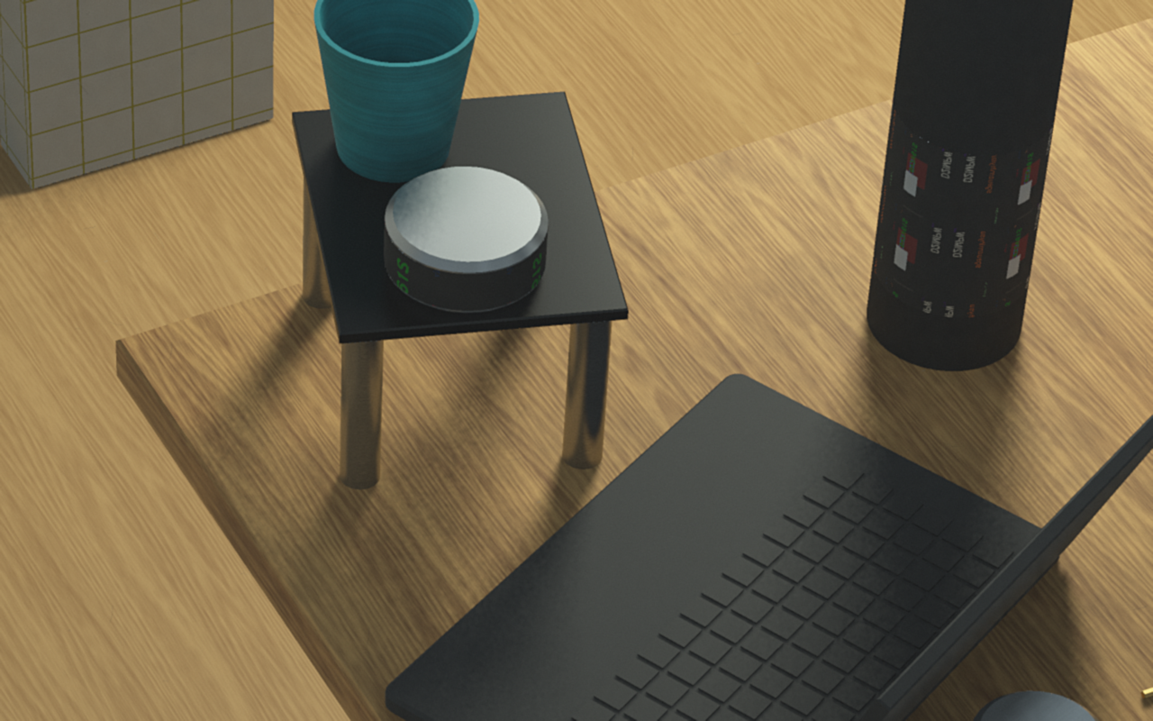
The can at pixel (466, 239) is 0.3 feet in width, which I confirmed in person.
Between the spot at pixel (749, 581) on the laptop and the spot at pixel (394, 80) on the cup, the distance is 1.1 feet.
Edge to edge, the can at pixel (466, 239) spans 0.3 feet.
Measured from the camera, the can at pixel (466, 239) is 7.8 feet away.
